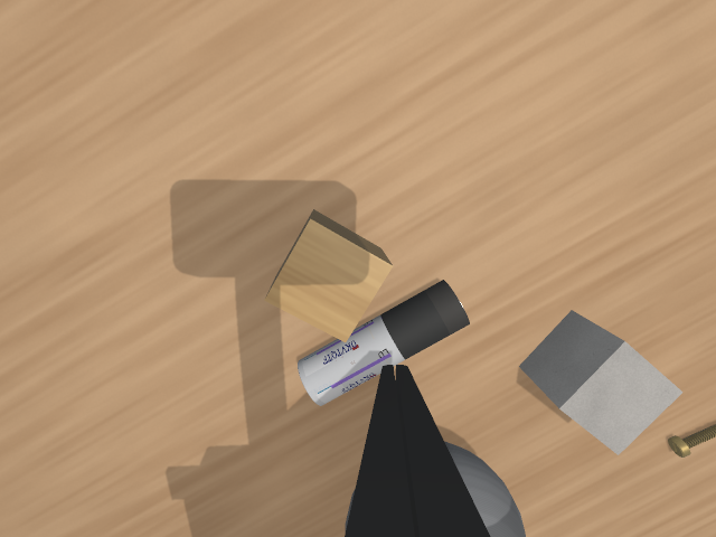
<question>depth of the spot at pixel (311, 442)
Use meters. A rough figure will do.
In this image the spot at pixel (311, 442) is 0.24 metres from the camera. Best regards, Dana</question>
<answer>0.24 metres</answer>
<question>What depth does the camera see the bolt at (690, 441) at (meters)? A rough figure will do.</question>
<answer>0.25 metres</answer>
